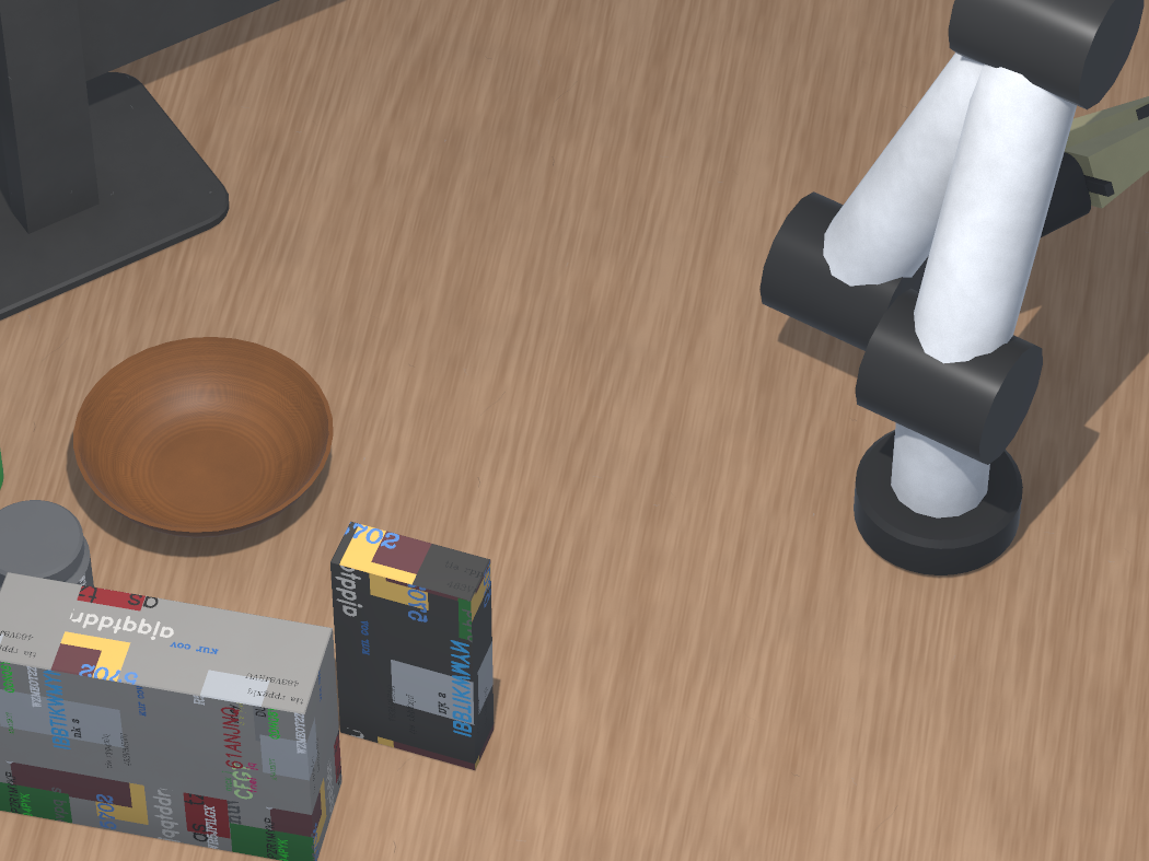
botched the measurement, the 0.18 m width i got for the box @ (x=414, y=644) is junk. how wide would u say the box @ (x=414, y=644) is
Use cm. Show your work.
Depth: about 283.6 cm
Opposite edges: (335, 647), (492, 644)
Apparent size = sqrt((492 - 335)^2 + (647 - 644)^2) = 157 px
Focal length: about 4630 px
Actual size = depth * apparent size / focal length = 283.6 * 157 / 4630 = 9.6 cm
